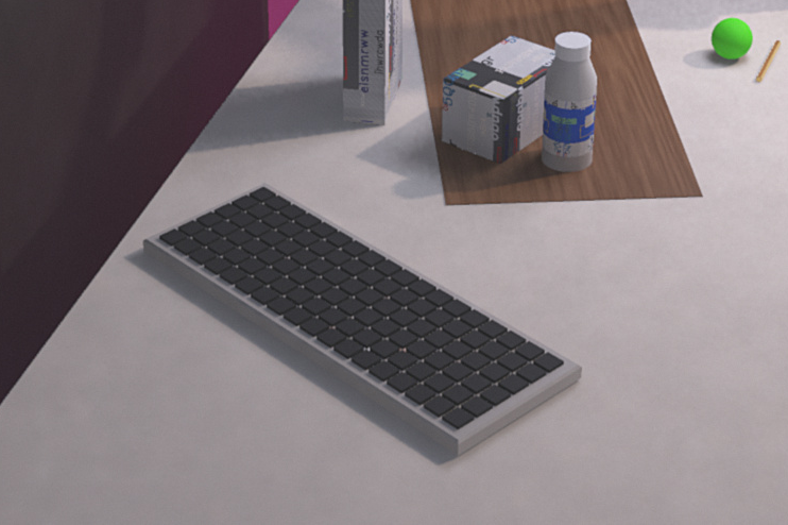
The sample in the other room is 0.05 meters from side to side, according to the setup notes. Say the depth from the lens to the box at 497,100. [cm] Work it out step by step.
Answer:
True size ≈ 9.0 cm
Edges: (443, 89), (543, 105)
Size in the image = √((543 - 443)² + (105 - 89)²) = 101 px
Focal length ≈ 1980 px
Distance from the camera = focal length × true size / size in the image = 1980 × 9.0 / 101 = 176.4 cm
